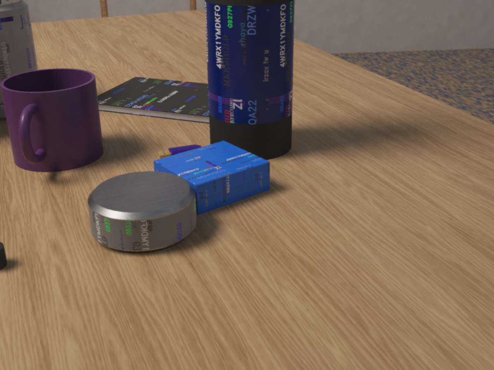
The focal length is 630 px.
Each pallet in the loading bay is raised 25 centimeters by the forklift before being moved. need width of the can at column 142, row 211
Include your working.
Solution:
Depth ≈ 49.4 cm
Endpoints: (89, 217), (195, 206)
Span in the image = sqrt((195 - 89)^2 + (217 - 206)^2) = 107 px
Real span = depth * span in the image / focal length = 49.4 * 107 / 630 = 8.4 cm
